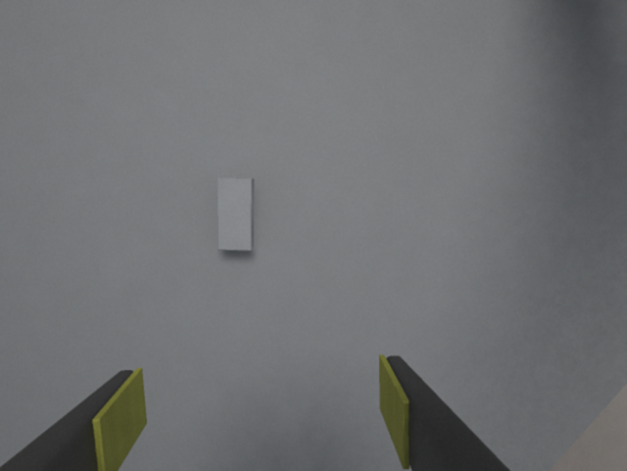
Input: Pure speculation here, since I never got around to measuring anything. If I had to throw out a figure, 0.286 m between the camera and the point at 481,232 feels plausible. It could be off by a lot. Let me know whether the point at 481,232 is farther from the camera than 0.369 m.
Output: no
